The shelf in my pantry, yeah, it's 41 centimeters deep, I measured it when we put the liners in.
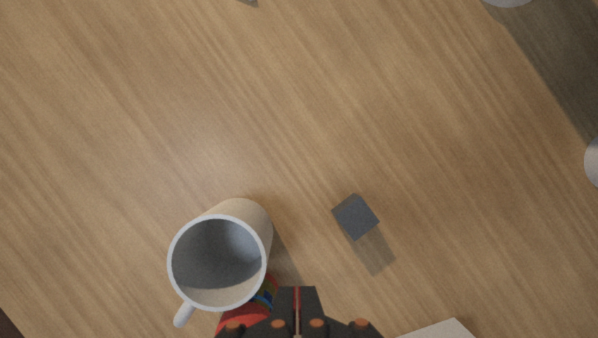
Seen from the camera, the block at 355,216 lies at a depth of 25.4 centimeters.
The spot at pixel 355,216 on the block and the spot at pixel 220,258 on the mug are 13 centimeters apart.
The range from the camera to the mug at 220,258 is 27.5 centimeters.
